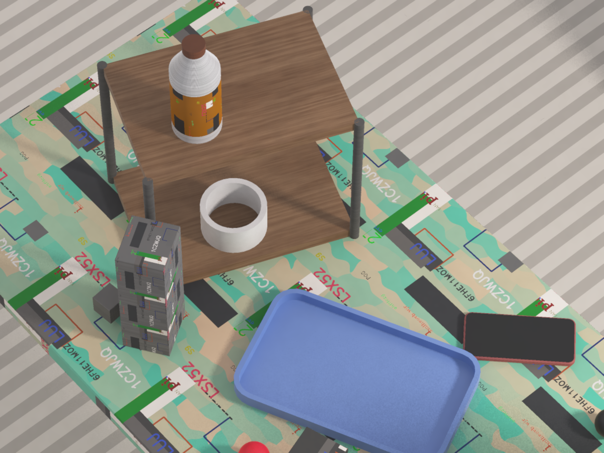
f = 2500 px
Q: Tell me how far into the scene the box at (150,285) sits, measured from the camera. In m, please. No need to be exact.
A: roughly 3.2 m
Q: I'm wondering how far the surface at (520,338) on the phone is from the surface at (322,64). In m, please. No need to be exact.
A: roughly 0.5 m
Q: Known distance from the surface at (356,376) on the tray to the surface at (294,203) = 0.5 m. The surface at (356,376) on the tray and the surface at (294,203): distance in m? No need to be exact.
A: 0.5 m
